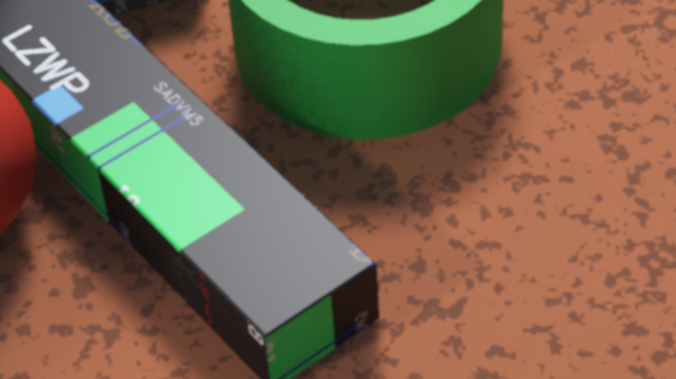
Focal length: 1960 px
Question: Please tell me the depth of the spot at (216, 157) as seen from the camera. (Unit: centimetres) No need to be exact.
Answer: Around 65 centimeters.

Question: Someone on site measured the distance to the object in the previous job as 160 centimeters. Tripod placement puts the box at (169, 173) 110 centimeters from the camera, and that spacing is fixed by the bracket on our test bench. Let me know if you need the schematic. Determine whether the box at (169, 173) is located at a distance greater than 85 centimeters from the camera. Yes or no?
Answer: yes

